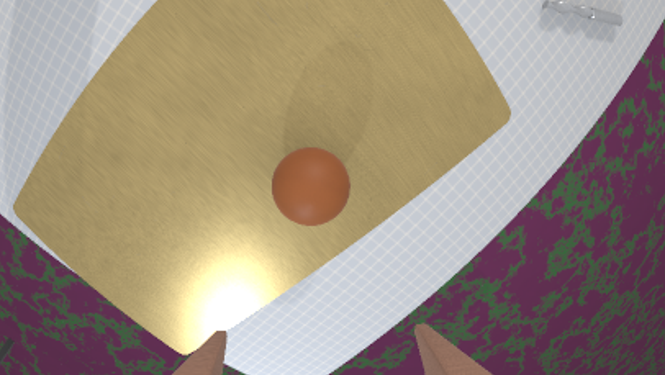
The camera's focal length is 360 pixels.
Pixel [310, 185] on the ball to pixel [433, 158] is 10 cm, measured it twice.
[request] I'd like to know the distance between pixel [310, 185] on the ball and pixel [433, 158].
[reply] 10 cm
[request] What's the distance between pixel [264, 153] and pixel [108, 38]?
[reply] 13.2 cm
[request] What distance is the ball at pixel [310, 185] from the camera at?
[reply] 19.5 cm
